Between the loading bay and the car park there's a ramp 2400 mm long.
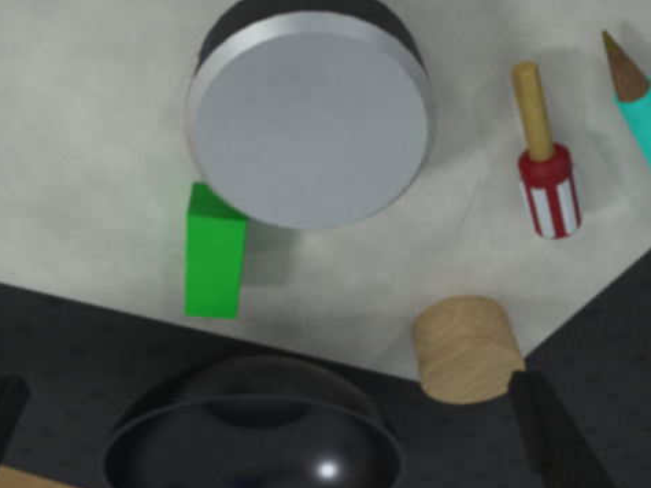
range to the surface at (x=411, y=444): 416 mm
